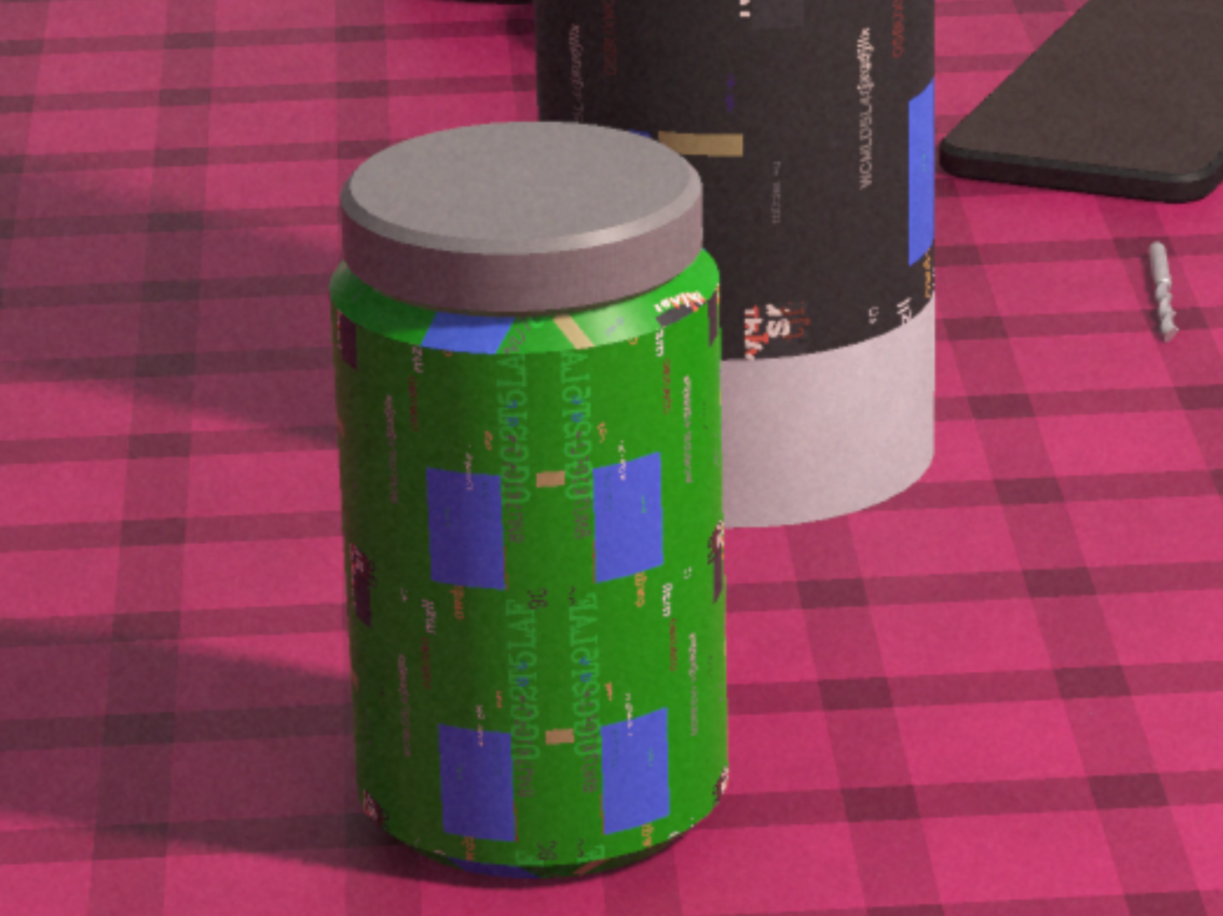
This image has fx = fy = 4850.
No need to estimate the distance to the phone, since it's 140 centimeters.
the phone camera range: 140 centimeters
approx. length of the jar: 15.4 centimeters
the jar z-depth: 95.2 centimeters
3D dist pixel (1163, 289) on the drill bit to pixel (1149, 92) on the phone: 14.1 centimeters
